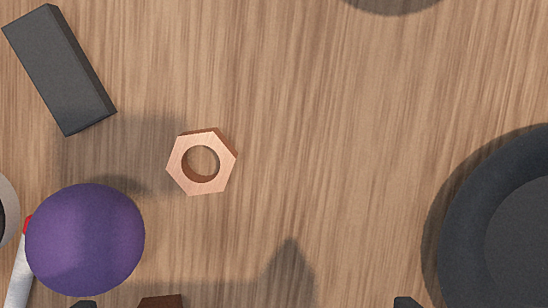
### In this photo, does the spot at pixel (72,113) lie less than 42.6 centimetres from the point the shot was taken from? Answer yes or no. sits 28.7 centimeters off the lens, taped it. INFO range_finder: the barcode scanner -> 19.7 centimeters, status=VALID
yes

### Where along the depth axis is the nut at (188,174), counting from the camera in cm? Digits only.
29.8

